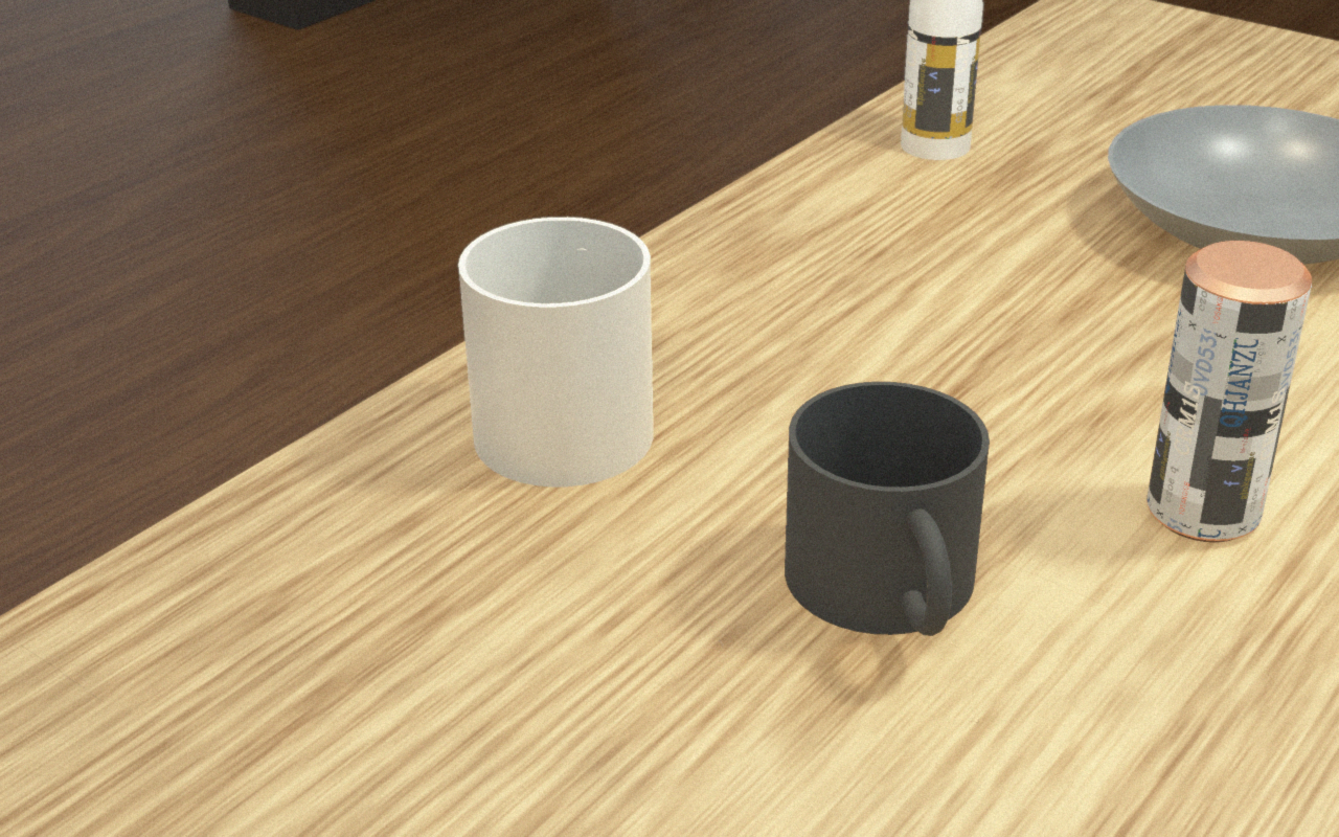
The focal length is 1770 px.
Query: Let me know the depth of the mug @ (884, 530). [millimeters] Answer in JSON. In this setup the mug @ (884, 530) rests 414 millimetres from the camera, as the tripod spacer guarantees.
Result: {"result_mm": 414}
